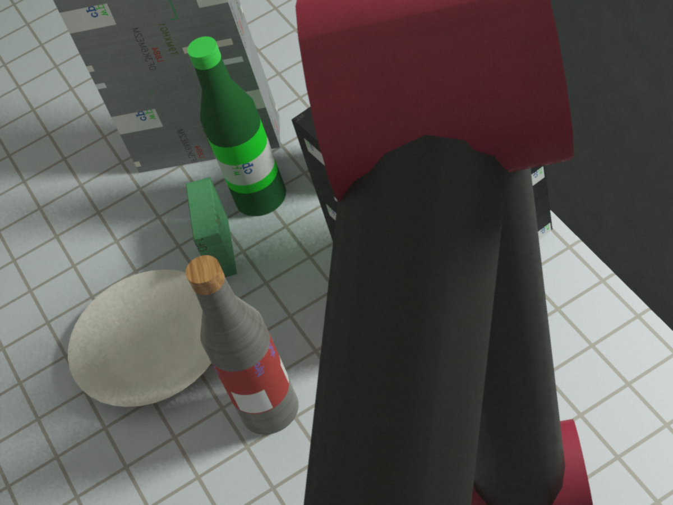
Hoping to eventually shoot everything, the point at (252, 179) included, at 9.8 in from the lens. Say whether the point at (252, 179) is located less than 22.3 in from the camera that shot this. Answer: no
